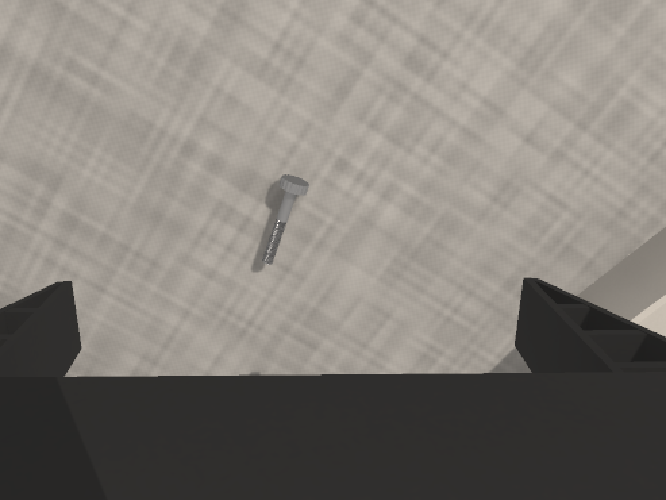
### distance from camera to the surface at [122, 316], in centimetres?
21.3 cm

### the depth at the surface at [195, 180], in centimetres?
19.4 cm

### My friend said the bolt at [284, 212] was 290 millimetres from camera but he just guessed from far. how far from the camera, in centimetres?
19.3 cm

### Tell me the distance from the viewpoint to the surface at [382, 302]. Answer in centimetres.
21.5 cm

